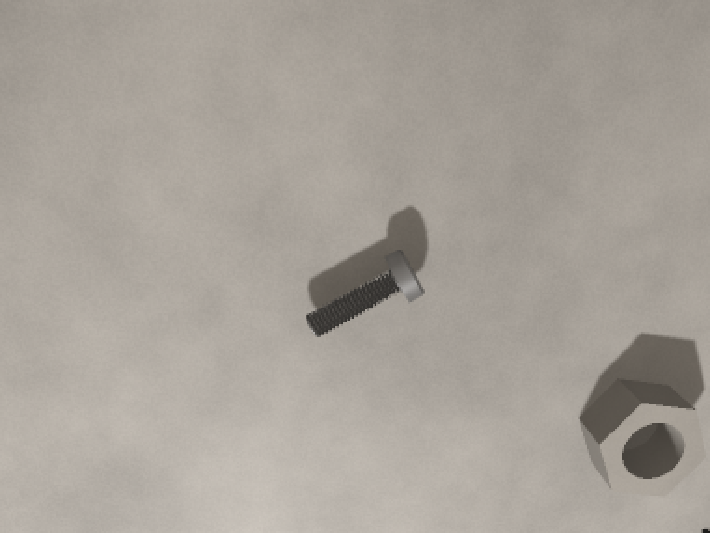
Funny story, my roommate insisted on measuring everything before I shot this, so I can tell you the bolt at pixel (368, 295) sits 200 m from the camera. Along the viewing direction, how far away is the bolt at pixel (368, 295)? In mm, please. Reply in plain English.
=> About 196 millimetres, going by the photo. Is 200 m a typo?
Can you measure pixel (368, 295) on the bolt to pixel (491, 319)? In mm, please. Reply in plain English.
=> Just about 43 millimetres.
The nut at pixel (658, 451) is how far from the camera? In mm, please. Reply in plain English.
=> Roughly 223 millimetres from the viewpoint.
